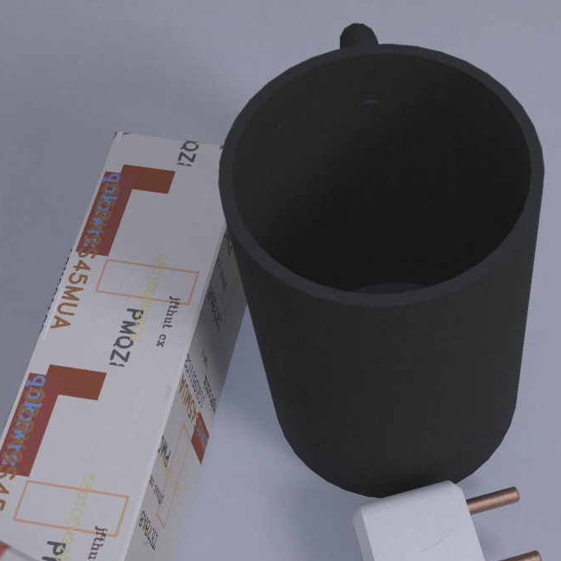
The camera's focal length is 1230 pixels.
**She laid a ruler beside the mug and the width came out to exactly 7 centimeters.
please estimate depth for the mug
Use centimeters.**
35.4 cm.

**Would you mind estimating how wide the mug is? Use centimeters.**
7 cm.

